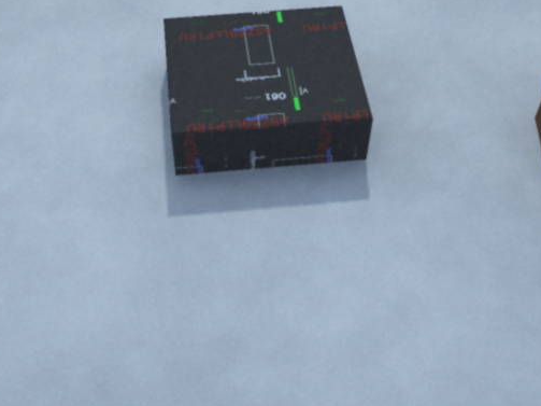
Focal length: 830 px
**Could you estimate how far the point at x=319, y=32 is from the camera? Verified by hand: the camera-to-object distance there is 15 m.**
I think there's been a mix-up: it looks like 15 inches, not 15 m.

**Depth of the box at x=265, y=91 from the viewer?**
14.1 inches

